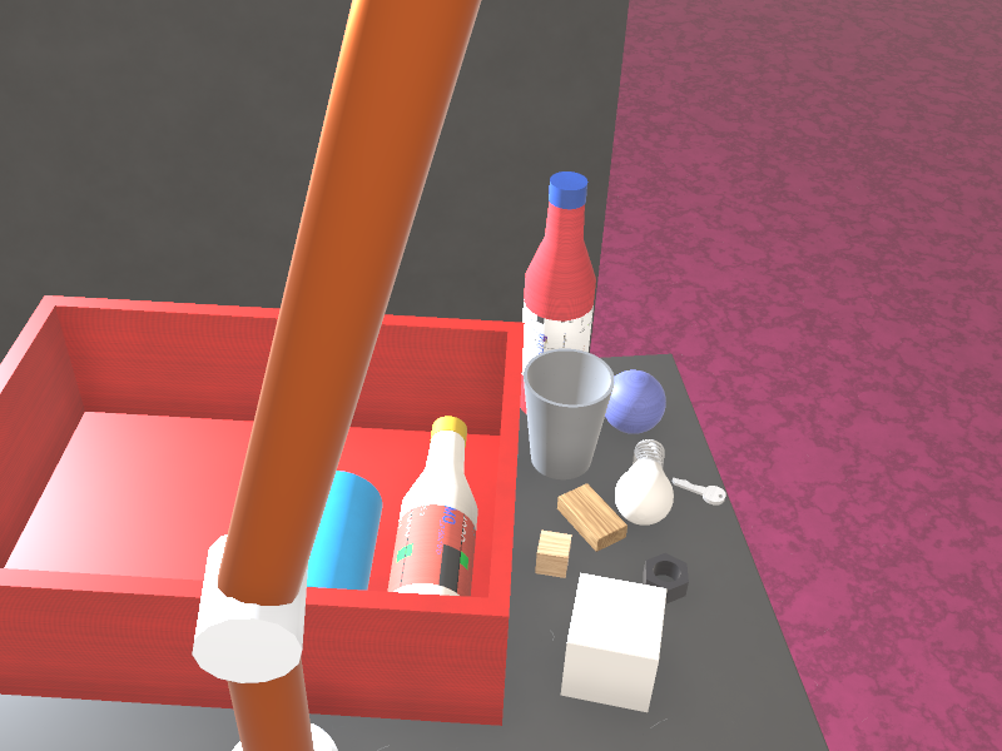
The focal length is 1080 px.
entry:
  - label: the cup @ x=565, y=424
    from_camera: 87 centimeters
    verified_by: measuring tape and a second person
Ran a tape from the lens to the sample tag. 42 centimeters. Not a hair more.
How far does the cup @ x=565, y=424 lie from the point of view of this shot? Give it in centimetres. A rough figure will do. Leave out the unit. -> 87
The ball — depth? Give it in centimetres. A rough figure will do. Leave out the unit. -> 93
